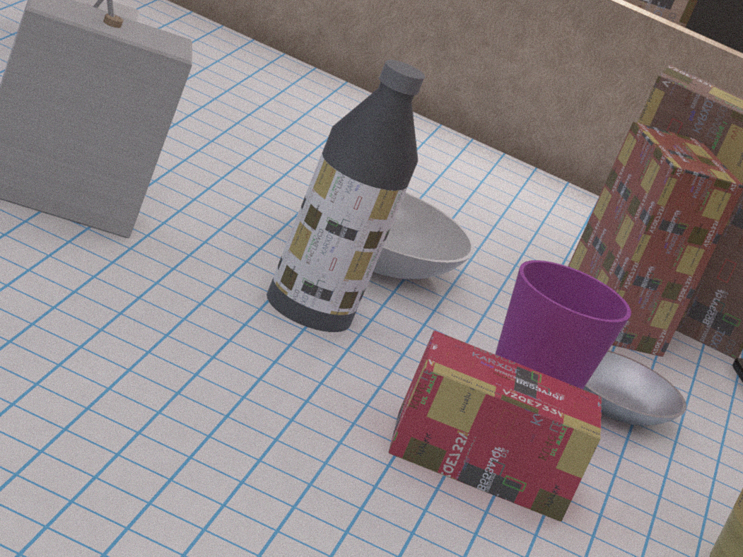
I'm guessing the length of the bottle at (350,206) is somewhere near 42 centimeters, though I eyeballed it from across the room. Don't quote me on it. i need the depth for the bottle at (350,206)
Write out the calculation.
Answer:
Real span ≈ 20.5 cm
Edges: (302, 325), (407, 64)
Span in the image = √((407 - 302)² + (325 - 64)²) = 281 px
Focal length ≈ 2000 px
Depth = focal length · real span / span in the image = 2000 · 20.5 / 281 = 145.9 cm
